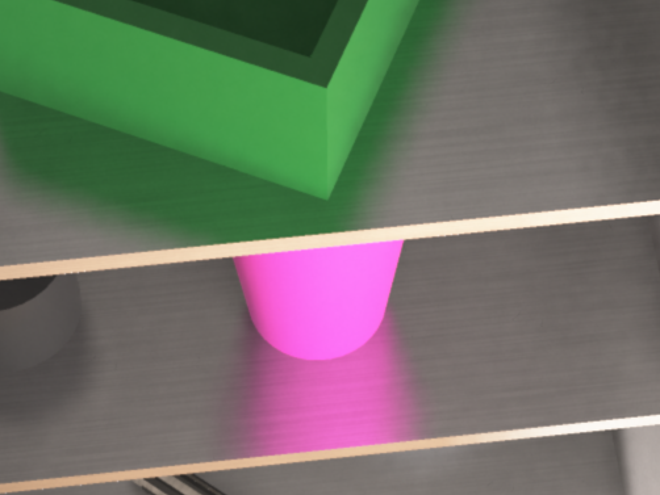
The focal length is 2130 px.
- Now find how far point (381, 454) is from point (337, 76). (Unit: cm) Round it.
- The straight-line distance between point (337, 76) and point (381, 454) is 35 centimeters.
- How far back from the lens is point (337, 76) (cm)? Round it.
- Point (337, 76) is at a depth of 56 centimeters.
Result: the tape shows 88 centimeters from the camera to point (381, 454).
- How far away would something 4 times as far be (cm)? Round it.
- Going by the figure you gave, it's 352 centimeters.
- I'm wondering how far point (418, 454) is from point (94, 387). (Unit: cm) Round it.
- The vector from point (94, 387) to point (418, 454) has a length of 19 centimeters.
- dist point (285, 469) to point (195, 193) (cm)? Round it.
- The straight-line distance between point (285, 469) and point (195, 193) is 30 centimeters.
